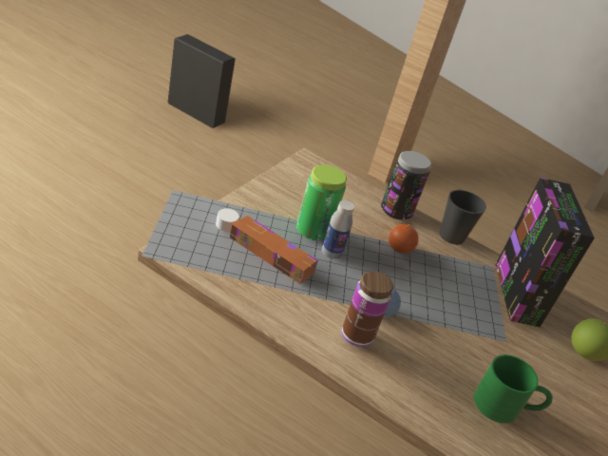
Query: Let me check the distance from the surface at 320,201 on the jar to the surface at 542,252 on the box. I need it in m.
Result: Just about 0.42 metres.
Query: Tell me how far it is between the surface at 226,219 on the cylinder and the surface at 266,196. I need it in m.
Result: Around 0.16 metres.
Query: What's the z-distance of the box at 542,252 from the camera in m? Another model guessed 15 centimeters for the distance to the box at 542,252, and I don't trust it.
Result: The box at 542,252 sits about 1.25 metres away.
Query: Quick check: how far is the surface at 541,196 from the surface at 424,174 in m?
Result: It's about 0.25 metres.
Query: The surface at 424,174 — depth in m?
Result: Depth: 1.45 metres.
